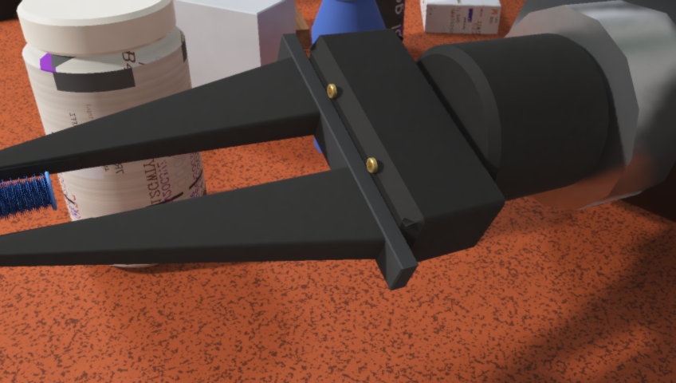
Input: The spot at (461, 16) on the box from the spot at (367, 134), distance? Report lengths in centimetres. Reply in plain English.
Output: The direct distance between the spot at (461, 16) on the box and the spot at (367, 134) works out to 41.2 centimeters.
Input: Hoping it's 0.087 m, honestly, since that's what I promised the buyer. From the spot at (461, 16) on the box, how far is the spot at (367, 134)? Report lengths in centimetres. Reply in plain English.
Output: The direct distance between the spot at (461, 16) on the box and the spot at (367, 134) works out to 41.2 centimeters.
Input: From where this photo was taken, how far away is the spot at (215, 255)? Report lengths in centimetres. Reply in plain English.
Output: The camera is separated from the spot at (215, 255) by 17.9 centimeters.
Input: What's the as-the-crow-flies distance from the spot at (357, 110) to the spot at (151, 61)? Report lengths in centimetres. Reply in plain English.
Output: A straight line from the spot at (357, 110) to the spot at (151, 61) would be 9.8 centimeters long.
